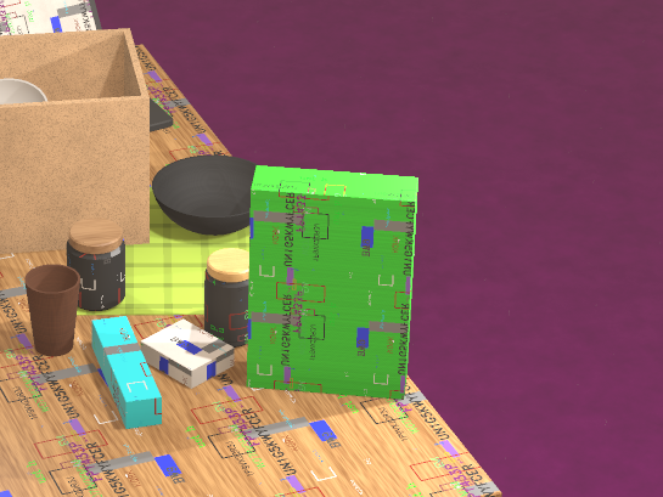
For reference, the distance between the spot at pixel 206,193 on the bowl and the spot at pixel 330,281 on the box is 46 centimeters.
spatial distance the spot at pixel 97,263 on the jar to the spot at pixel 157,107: 49 centimeters
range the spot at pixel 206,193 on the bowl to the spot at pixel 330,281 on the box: 46 centimeters
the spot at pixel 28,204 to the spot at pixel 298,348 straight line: 43 centimeters
